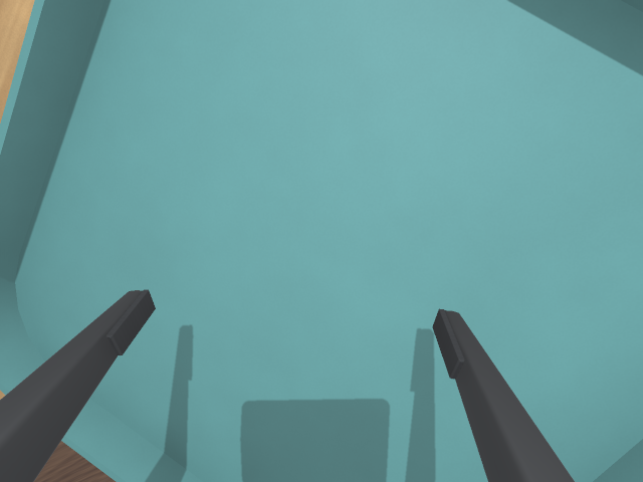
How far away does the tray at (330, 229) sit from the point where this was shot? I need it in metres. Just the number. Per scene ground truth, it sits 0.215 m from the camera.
0.215
